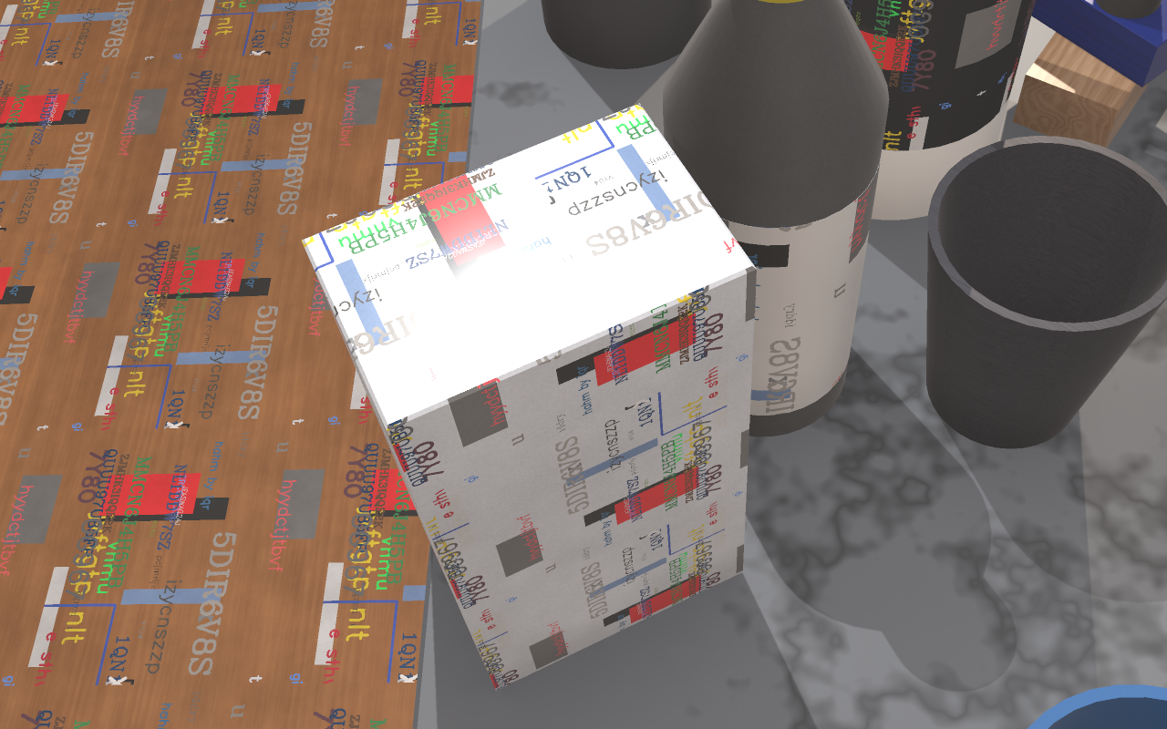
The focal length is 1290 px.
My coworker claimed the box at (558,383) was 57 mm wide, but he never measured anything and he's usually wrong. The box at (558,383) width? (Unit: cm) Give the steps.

Depth: about 29.8 cm
Edges: (398, 465), (754, 313)
Size in the image = sqrt((754 - 398)^2 + (465 - 313)^2) = 387 px
Actual size = depth * size in the image / focal length = 29.8 * 387 / 1290 = 8.9 cm
